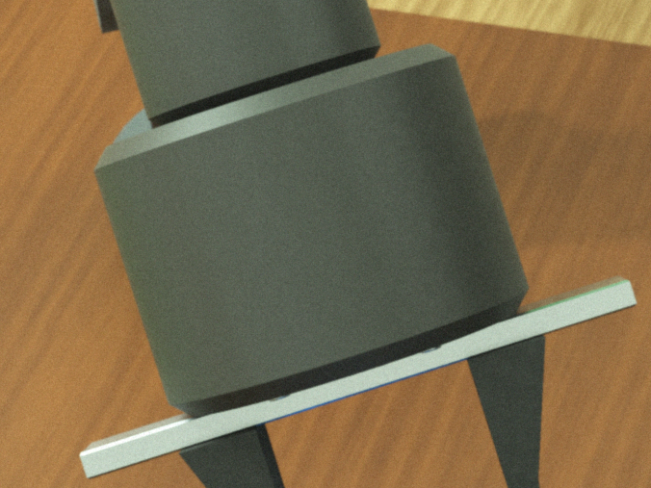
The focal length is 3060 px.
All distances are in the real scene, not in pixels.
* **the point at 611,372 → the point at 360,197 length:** 44.5 cm
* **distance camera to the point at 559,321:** 66.1 cm
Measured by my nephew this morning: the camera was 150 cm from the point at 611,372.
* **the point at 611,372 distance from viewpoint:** 150 cm
